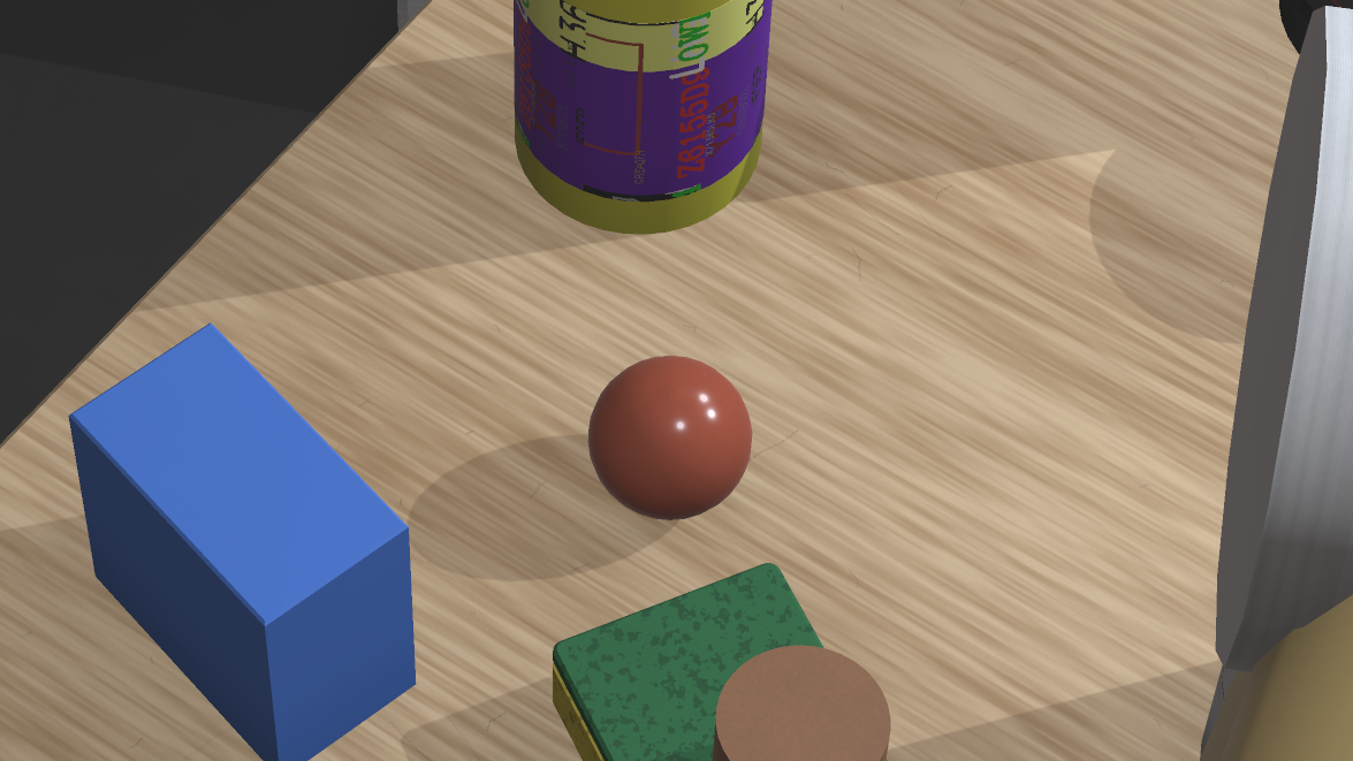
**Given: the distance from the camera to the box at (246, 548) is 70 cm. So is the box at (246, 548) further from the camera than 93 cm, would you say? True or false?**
false

